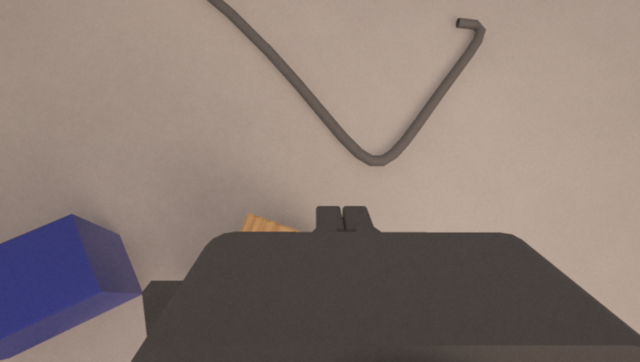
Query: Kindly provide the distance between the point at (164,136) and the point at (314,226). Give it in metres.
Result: about 0.1 meters
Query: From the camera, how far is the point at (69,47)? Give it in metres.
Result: about 0.24 meters
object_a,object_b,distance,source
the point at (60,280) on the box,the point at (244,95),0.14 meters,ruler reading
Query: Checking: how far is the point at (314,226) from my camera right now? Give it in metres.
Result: about 0.23 meters
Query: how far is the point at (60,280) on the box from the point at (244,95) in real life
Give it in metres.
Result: 0.14 meters
